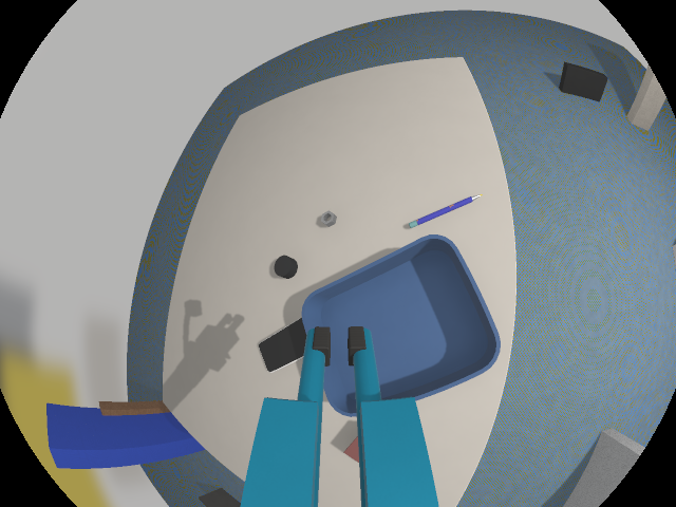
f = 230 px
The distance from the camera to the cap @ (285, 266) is 424 millimeters.
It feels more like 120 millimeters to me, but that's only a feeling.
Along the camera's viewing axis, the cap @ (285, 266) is 424 millimeters out.
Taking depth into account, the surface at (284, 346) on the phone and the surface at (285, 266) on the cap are 153 millimeters apart.
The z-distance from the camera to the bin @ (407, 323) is 321 millimeters.
